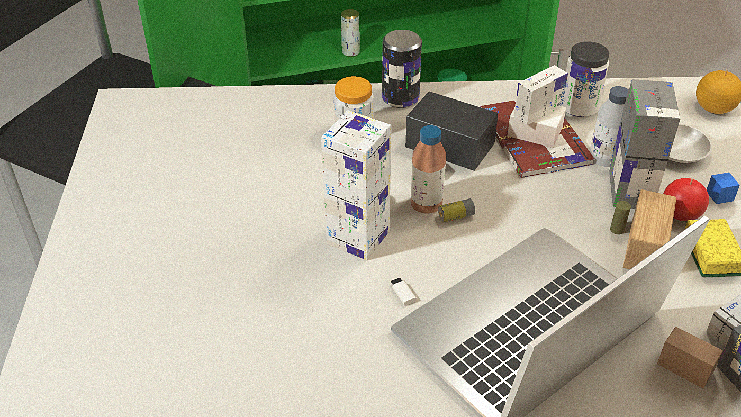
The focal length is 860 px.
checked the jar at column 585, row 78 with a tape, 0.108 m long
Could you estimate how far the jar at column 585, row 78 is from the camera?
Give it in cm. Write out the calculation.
Actual span = 10.8 cm (as stated)
Endpoints: (577, 116), (592, 42)
Span in the image = √((592 − 577)² + (116 − 42)²) = 76 px
Depth = focal length × actual span ÷ span in the image = 860 × 10.8 ÷ 76 = 122.2 cm
